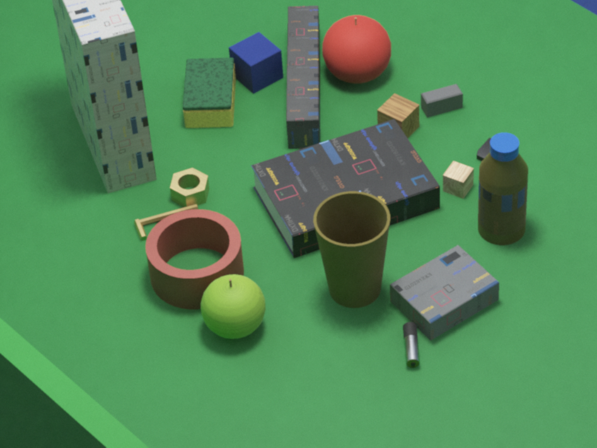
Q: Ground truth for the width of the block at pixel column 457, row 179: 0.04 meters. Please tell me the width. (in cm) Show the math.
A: True size = 4.0 cm (from the question)
There's nothing to calculate: the width is 4.0 cm.
